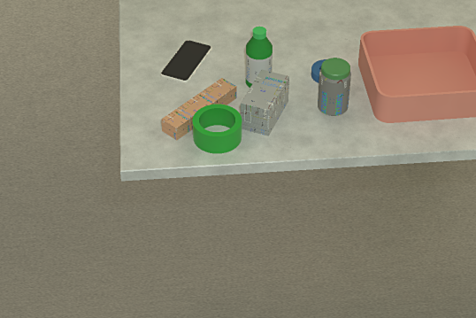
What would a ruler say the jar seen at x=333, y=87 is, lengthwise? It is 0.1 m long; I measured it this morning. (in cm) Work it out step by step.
True size ≈ 10.0 cm, as given
There's nothing to calculate: the length is 10.0 cm.
